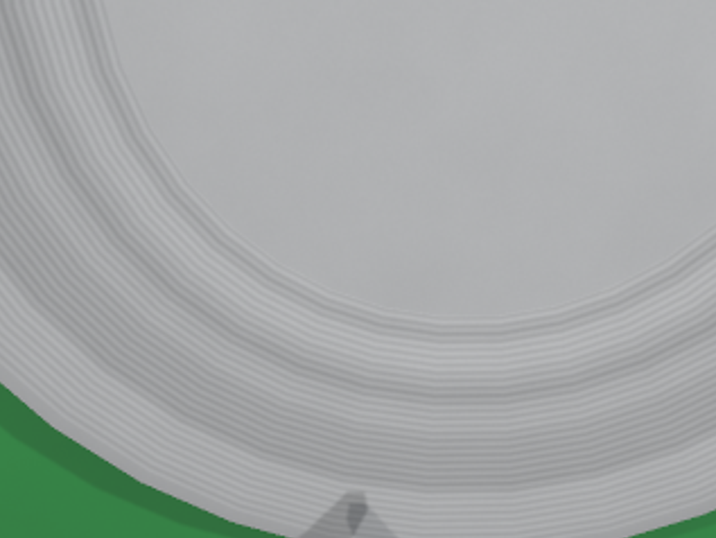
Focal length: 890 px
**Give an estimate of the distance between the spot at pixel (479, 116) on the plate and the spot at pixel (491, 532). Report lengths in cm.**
roughly 8.8 centimetres

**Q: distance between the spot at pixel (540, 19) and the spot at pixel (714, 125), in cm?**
roughly 4 centimetres

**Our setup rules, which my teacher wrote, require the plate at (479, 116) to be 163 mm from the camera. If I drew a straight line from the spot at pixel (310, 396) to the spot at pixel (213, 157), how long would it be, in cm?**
roughly 5.3 centimetres

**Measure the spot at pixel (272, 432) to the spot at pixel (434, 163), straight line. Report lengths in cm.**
roughly 6.4 centimetres

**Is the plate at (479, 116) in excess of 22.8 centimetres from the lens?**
no

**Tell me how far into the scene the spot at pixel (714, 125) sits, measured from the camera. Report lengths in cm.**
roughly 17.4 centimetres

